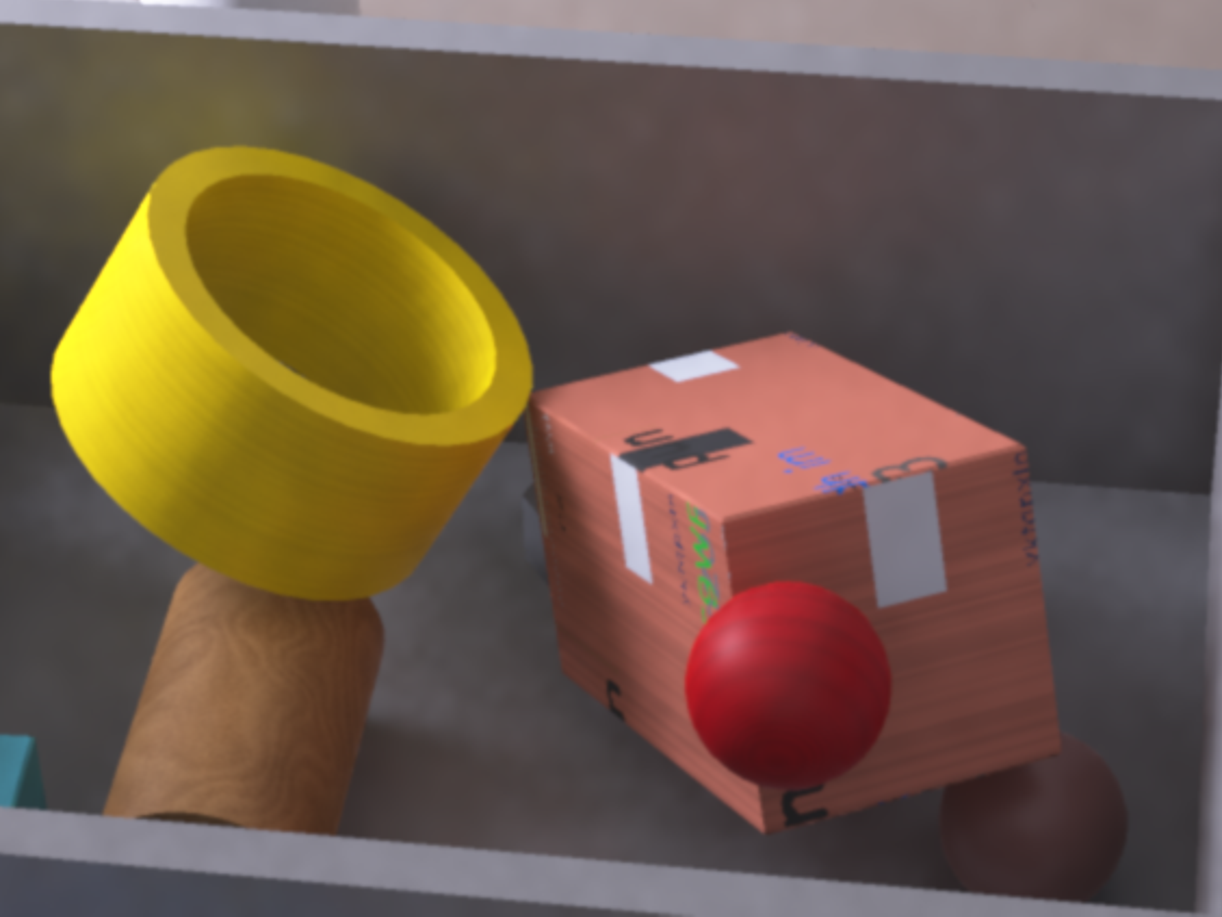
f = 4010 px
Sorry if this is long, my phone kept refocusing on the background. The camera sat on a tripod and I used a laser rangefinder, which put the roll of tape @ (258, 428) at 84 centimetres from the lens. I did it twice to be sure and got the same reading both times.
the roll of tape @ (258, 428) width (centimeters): 9
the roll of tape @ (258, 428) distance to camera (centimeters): 84
